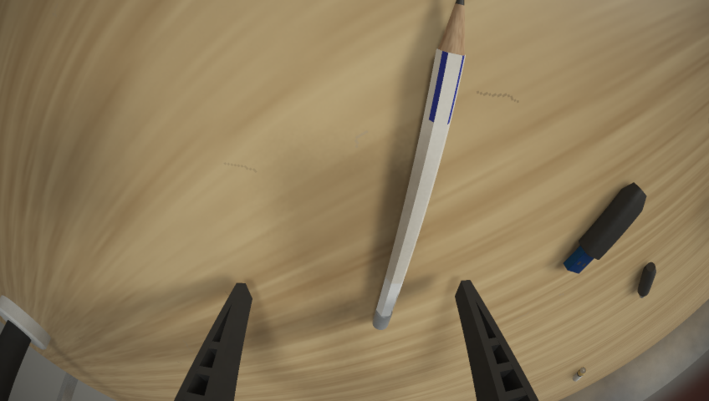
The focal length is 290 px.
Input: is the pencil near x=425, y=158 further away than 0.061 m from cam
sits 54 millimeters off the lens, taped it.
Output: no
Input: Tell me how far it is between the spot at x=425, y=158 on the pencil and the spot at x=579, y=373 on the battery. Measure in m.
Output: 0.329 m
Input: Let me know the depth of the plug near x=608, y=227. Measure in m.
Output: 0.068 m
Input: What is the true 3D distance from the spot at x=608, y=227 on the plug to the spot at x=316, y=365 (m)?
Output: 0.133 m
